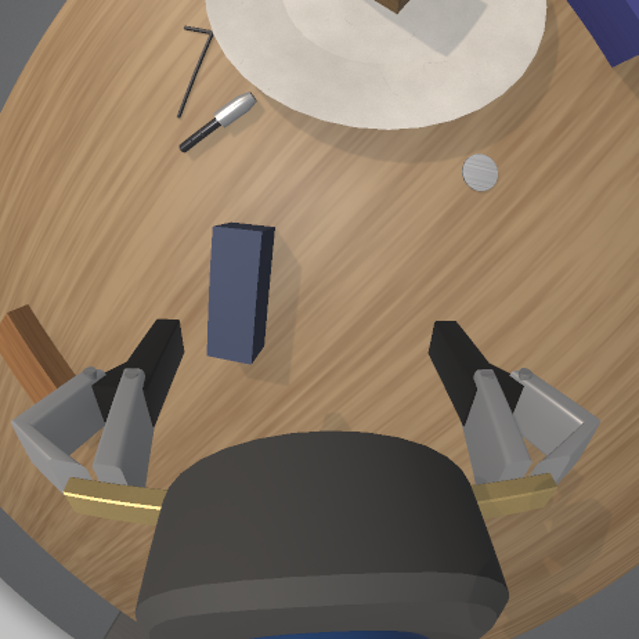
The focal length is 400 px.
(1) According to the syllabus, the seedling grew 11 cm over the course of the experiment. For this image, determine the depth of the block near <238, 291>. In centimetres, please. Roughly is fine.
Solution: 21 cm.
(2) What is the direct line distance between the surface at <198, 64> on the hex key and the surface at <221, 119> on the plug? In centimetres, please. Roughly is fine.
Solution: 5 cm.
